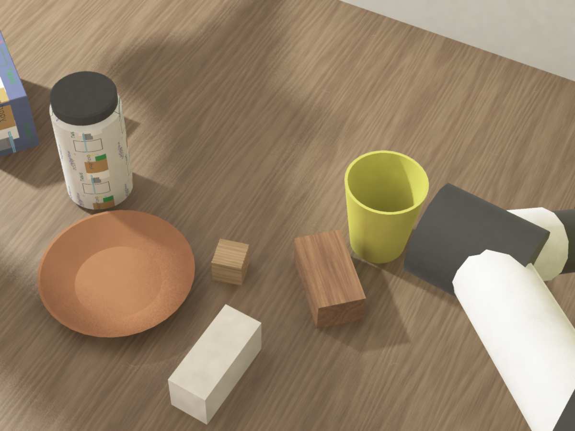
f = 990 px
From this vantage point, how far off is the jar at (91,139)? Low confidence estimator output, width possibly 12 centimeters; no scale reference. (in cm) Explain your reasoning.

Actual size ≈ 7.1 cm
Opposite edges: (58, 148), (126, 132)
Size in the image = √((126 − 58)² + (148 − 132)²) = 70 px
Depth = focal length × actual size / size in the image = 990 × 7.1 / 70 = 100.4 cm
